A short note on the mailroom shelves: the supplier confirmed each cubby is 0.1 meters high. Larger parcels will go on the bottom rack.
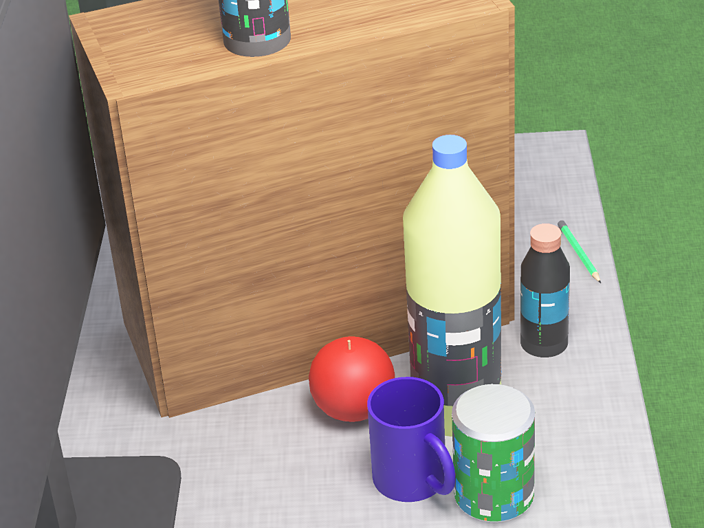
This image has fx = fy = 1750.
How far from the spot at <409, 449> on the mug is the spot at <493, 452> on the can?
0.09 meters
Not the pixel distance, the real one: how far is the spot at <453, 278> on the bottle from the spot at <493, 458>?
0.17 meters
